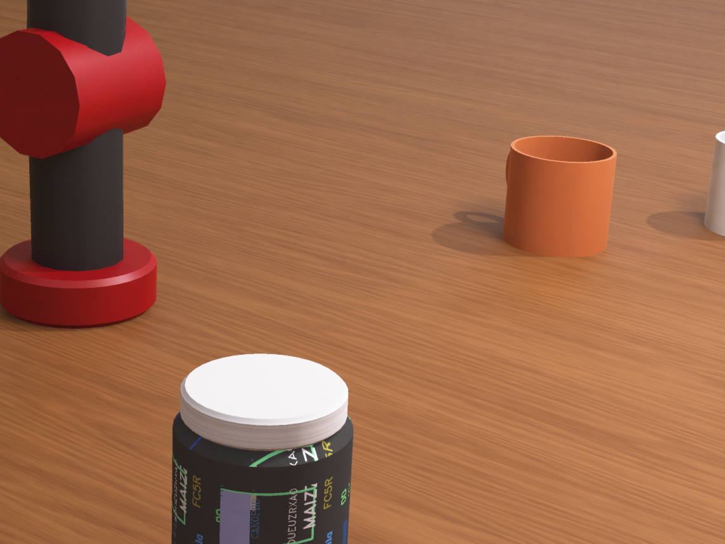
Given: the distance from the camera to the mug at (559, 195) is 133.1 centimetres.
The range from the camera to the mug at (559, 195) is 133.1 centimetres.
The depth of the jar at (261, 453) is 69.6 centimetres.
